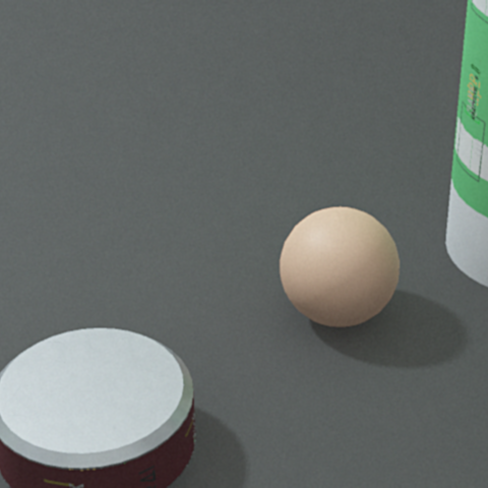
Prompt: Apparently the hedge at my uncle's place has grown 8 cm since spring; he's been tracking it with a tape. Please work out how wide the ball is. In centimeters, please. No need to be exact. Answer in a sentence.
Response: My estimate is 6 cm.

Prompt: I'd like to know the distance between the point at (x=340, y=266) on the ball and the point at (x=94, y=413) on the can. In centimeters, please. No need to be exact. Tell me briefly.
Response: About 13 cm apart.

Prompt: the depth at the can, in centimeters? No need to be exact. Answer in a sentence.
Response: Its depth is about 53 cm.

